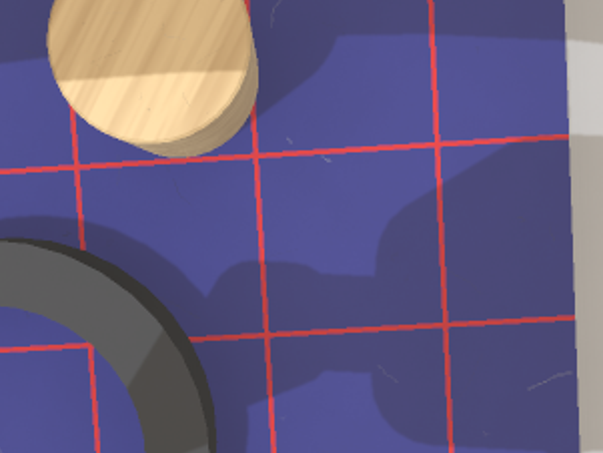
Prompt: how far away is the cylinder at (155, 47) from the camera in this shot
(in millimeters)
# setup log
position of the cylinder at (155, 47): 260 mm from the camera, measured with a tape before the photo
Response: 260 mm

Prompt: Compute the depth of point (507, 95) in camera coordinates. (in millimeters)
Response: 334 mm

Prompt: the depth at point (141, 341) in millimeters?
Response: 303 mm

